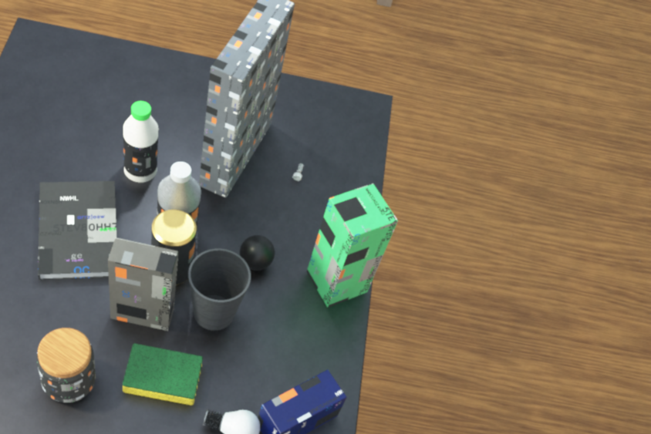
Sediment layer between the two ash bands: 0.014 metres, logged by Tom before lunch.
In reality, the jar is 0.07 metres wide.
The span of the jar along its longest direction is 0.11 metres.
